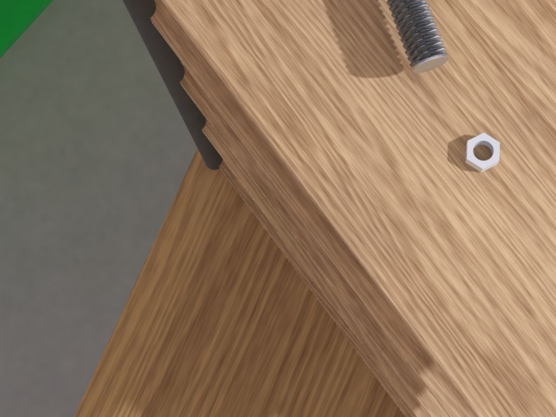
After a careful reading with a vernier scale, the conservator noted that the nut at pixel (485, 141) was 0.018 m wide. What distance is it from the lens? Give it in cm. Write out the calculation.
Real size ≈ 1.8 cm (your figure)
Opposite edges: (467, 142), (497, 162)
Size in pixels = sqrt((497 - 467)^2 + (162 - 142)^2) = 36 px
Focal length ≈ 1290 px
Depth = focal length * real size / size in pixels = 1290 * 1.8 / 36 = 64.5 cm
